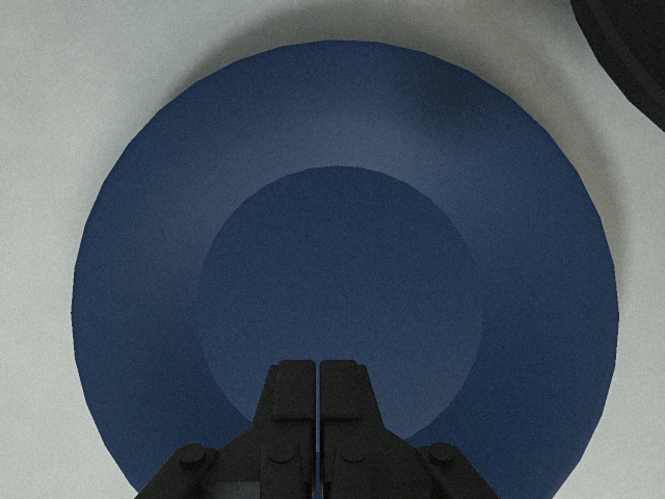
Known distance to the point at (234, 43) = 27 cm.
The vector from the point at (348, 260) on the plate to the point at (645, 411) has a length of 14 cm.
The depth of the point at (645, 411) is 25 cm.
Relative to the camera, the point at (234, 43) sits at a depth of 27 cm.
